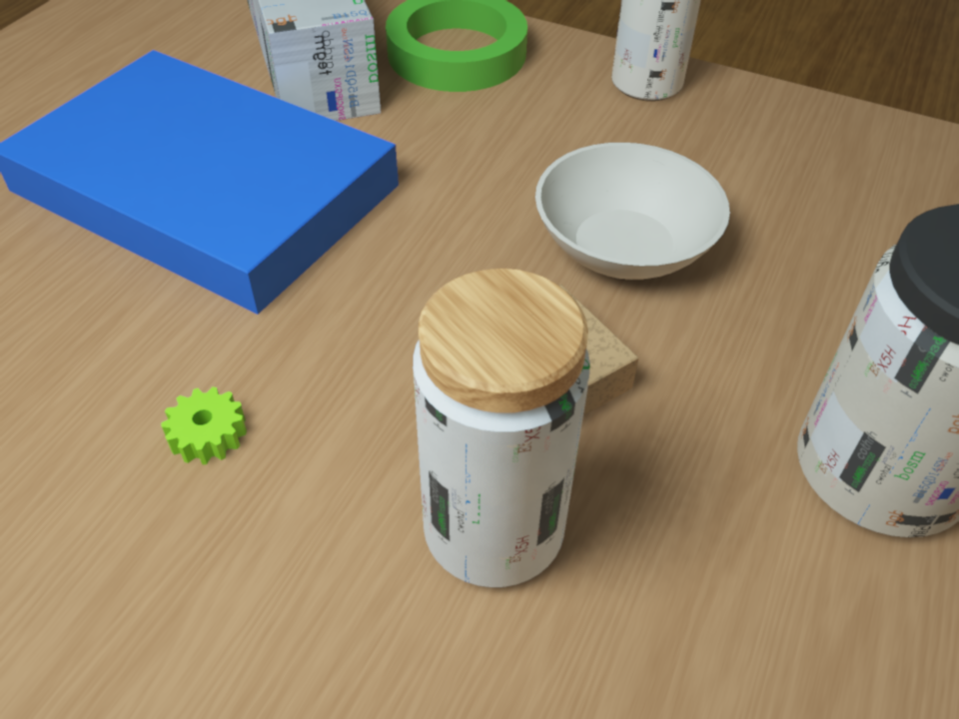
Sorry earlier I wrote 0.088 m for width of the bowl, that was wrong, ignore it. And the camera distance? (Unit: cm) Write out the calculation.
Real size: about 11.0 cm
Edge pixels: (538, 211), (728, 211)
Size in pixels = 728 - 538 = 190 px
Focal length: about 900 px
Depth = focal length * real size / size in pixels = 900 * 11.0 / 190 = 52.1 cm
